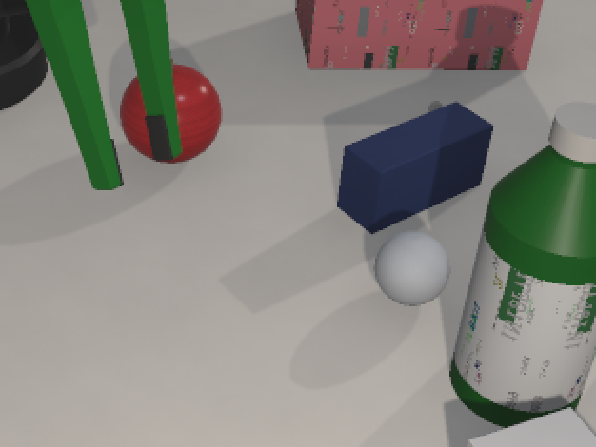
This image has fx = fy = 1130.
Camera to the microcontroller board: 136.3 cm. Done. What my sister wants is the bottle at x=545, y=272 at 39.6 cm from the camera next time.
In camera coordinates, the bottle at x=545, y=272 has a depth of 52.6 cm.
